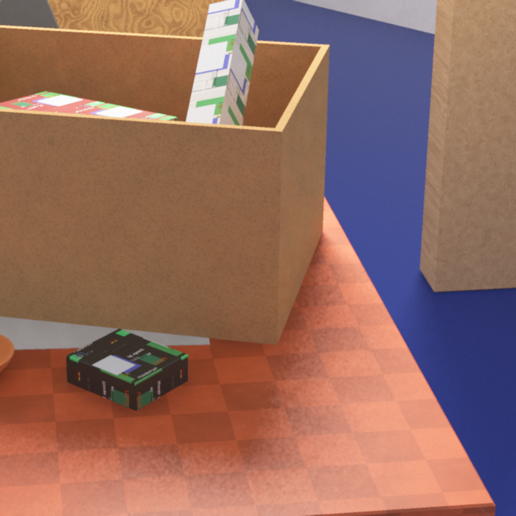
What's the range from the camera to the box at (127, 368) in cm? 138cm
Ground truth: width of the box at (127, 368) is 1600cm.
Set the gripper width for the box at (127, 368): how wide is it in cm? Roughly 10cm. The 1600cm figure must have the wrong number or unit.
